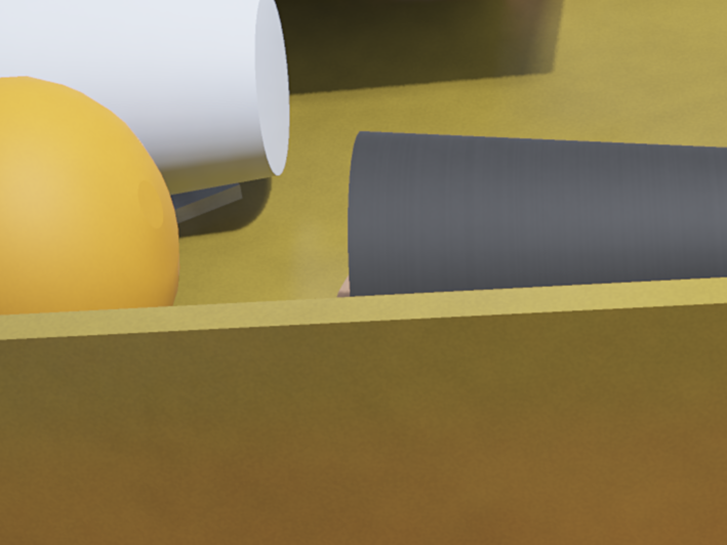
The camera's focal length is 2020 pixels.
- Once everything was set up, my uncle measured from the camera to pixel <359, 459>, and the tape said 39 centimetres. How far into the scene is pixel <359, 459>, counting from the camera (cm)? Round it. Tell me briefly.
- The distance between the lens and pixel <359, 459> is 39 centimetres.
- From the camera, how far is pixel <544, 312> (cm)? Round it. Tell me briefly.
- The distance from the camera to pixel <544, 312> is 37 centimetres.
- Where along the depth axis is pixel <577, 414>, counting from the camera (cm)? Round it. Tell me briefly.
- The depth of pixel <577, 414> is 38 centimetres.
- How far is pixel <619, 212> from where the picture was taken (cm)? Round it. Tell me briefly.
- Pixel <619, 212> is at a depth of 41 centimetres.
